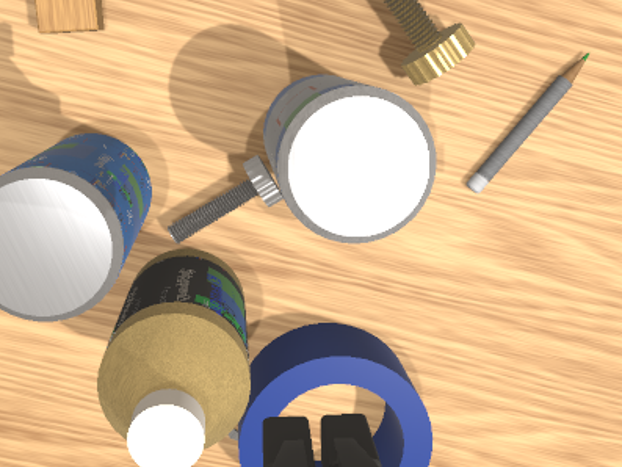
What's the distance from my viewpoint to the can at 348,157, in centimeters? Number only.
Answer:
28.9
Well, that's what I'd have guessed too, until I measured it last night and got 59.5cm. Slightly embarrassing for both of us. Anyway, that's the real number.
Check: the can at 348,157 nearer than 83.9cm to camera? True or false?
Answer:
true
